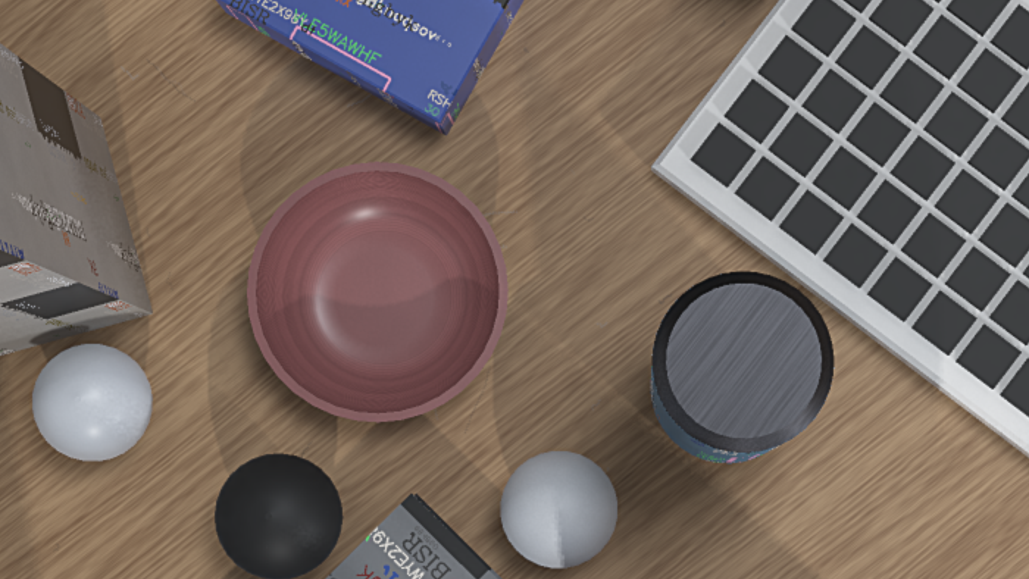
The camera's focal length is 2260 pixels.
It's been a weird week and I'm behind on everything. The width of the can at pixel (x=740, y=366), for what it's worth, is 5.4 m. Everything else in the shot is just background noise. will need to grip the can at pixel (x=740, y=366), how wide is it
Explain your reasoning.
5.4 m can't be right, so I'll go by the picture.
Depth ≈ 65.6 cm
Opposite edges: (655, 406), (823, 322)
Apparent size = √((823 − 655)² + (406 − 322)²) = 188 px
Physical size = depth × apparent size ÷ focal length = 65.6 × 188 ÷ 2260 = 5.5 cm
